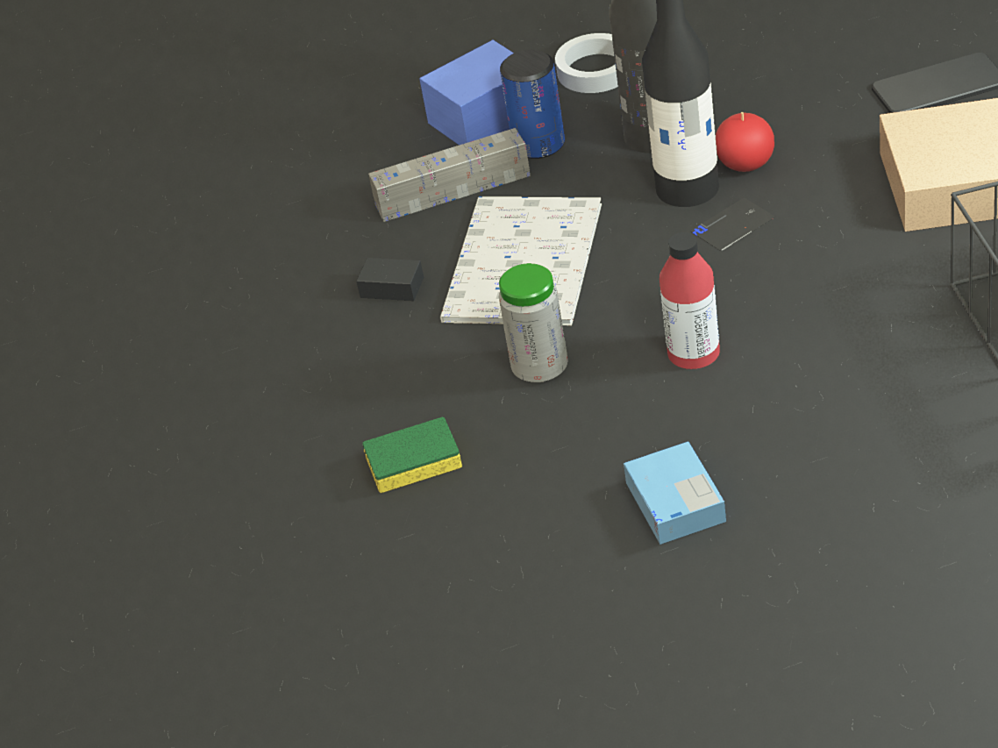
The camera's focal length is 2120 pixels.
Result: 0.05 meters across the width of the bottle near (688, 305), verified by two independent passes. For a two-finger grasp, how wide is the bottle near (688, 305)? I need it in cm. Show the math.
Physical span = 5.0 cm (given)
So the width is 5.0 cm.
